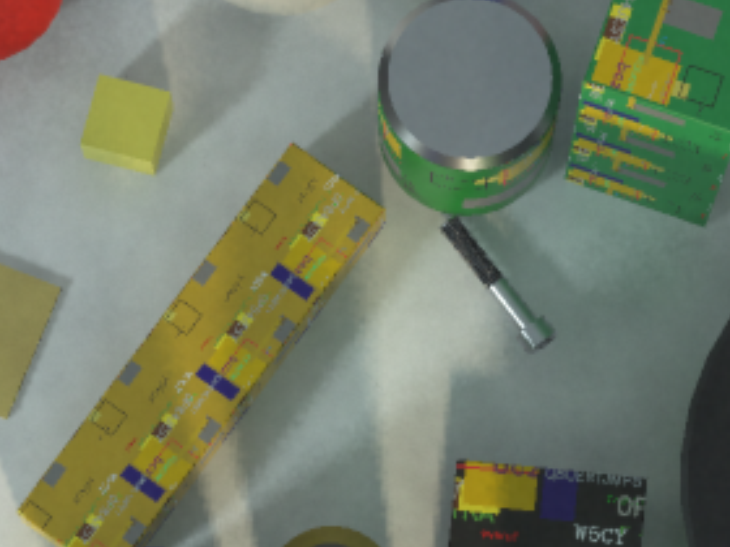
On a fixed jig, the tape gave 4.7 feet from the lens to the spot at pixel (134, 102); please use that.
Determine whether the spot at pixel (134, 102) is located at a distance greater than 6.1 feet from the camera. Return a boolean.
false
